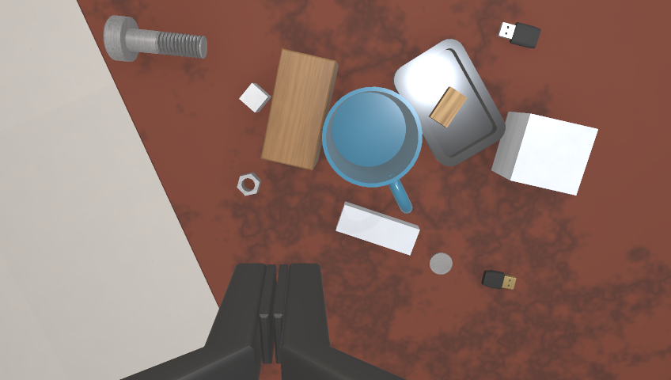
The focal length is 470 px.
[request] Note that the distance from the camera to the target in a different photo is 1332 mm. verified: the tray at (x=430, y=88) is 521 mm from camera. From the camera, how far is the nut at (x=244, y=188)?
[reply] 546 mm.
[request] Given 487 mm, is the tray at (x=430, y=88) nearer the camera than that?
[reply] No.
